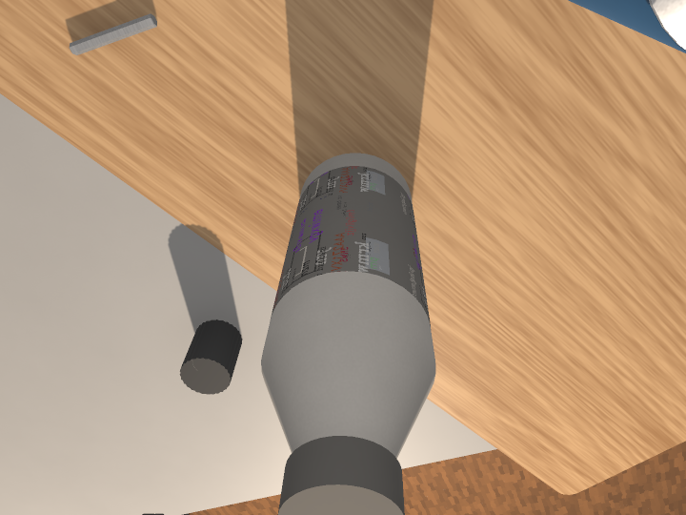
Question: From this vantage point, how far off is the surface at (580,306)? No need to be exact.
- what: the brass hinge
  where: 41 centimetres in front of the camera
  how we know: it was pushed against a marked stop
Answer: 29 centimetres.

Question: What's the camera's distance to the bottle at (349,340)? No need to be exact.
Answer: 14 centimetres.

